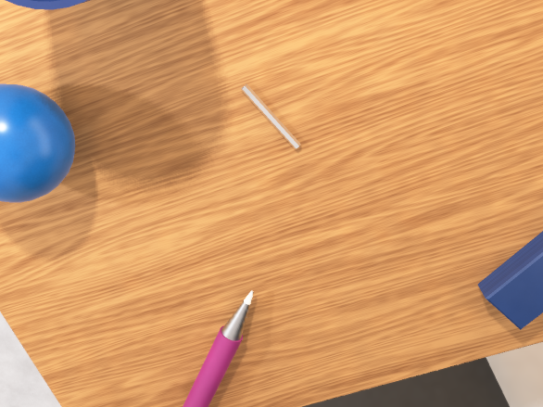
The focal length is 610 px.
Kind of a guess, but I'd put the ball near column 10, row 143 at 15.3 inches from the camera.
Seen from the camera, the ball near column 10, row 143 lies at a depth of 12.1 inches.
